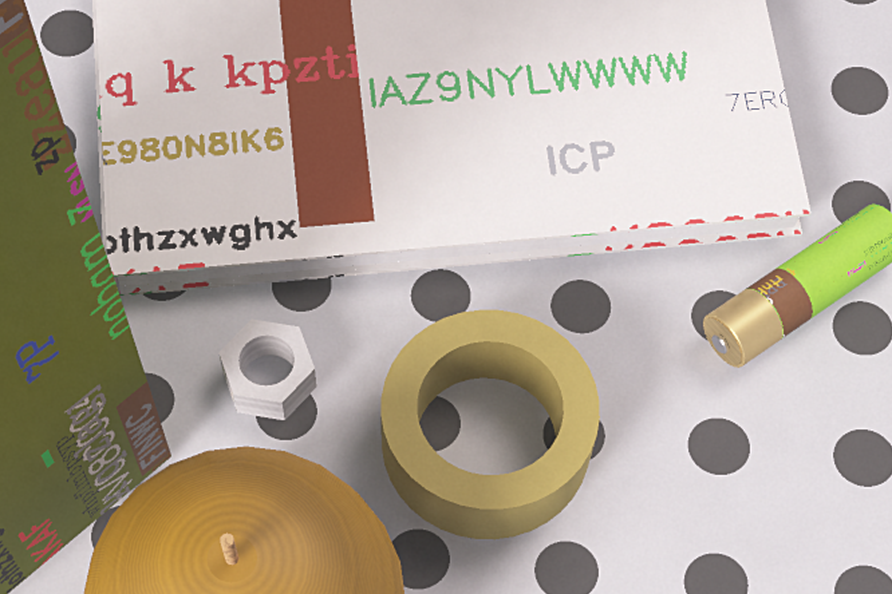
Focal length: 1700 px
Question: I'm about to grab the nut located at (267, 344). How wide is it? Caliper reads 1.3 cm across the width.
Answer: Edge to edge, the nut located at (267, 344) spans 1.3 cm.

